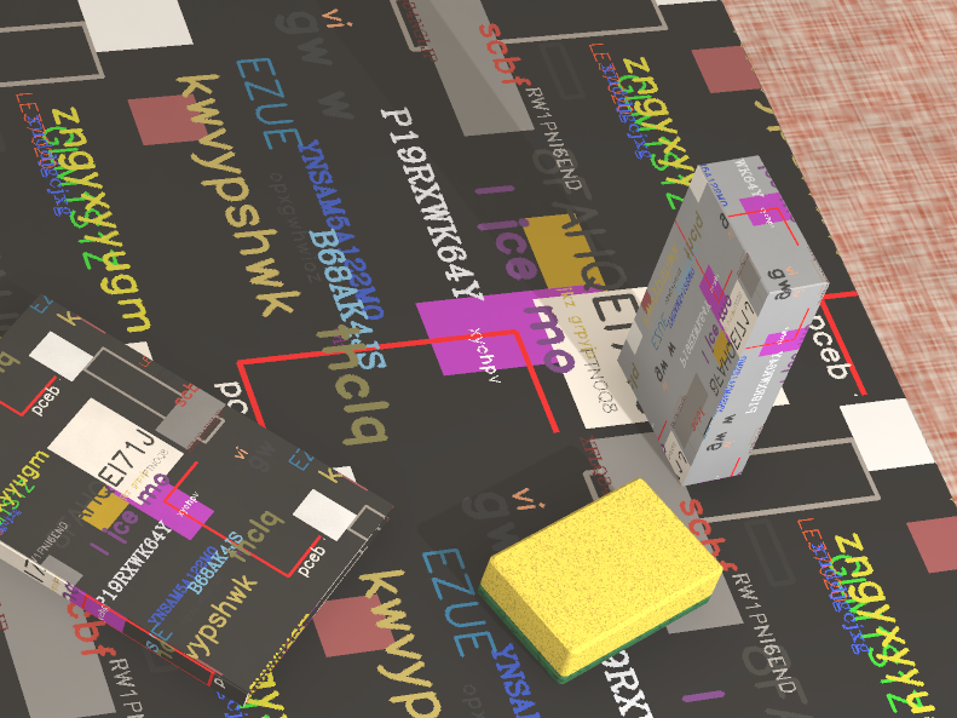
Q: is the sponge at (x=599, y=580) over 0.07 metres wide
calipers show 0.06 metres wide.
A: nope
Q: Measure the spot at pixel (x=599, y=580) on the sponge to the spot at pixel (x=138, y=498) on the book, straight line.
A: Between the spot at pixel (x=599, y=580) on the sponge and the spot at pixel (x=138, y=498) on the book, the distance is 0.19 metres.
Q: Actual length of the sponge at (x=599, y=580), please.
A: The span of the sponge at (x=599, y=580) along its longest direction is 0.09 metres.
